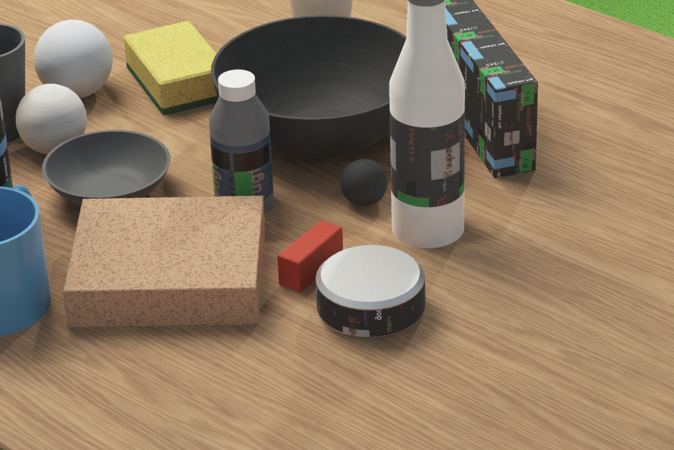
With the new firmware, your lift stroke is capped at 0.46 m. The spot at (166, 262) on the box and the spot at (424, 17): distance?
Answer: 0.28 m.
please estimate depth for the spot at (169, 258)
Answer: 1.62 m.
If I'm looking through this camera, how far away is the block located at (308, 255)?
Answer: 1.63 m.
